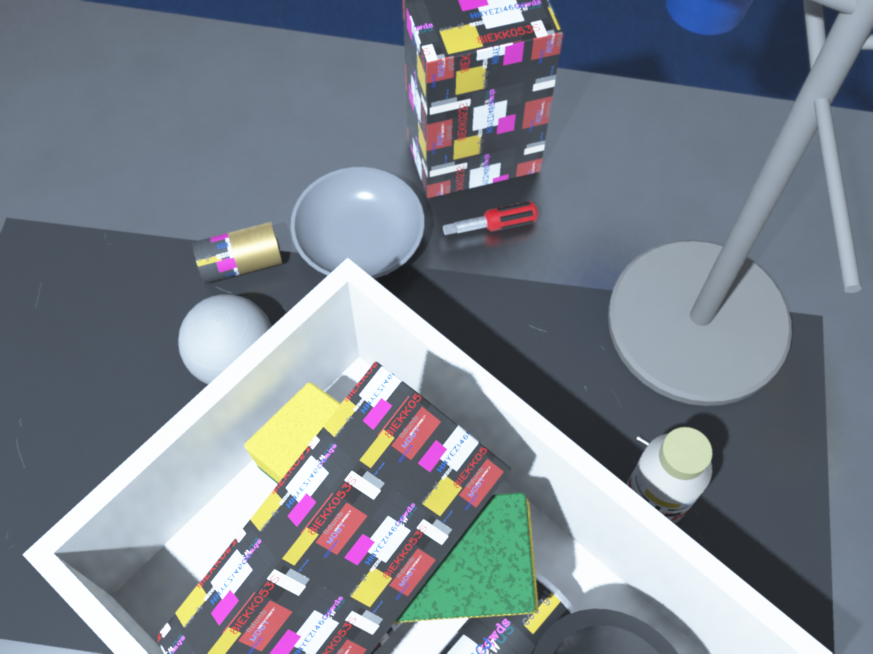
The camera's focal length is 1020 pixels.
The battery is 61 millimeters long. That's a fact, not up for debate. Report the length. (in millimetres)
61 millimeters
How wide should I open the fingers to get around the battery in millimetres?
32 millimeters
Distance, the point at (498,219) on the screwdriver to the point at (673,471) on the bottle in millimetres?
261 millimeters
